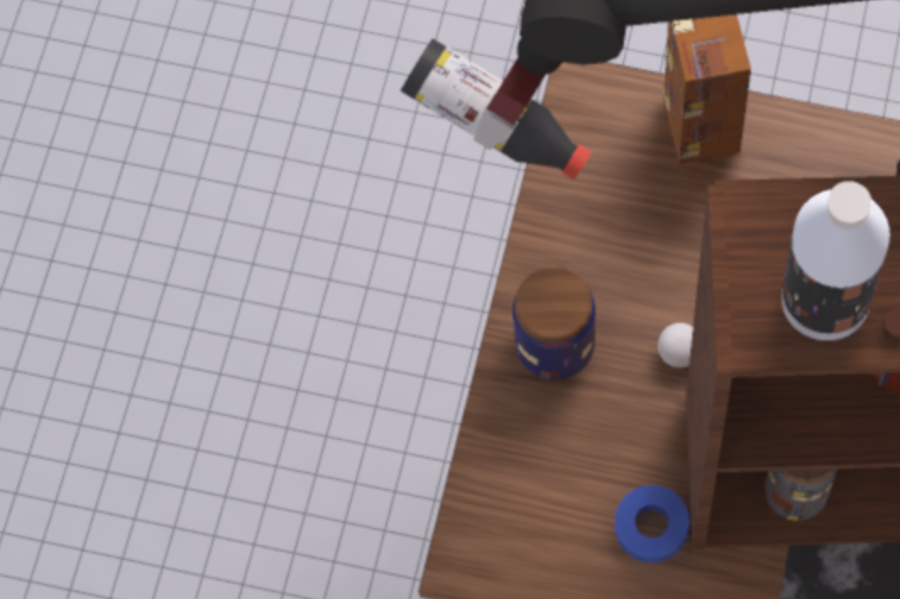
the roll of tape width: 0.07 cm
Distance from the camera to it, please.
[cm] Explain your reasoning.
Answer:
0.07 cm can't be right, so I'll go by the picture.
Physical size ≈ 6.8 cm
Edges: (614, 524), (687, 524)
Size in the image = 687 - 614 = 73 px
Focal length ≈ 2400 px
Depth = focal length · physical size / size in the image = 2400 · 6.8 / 73 = 223.6 cm
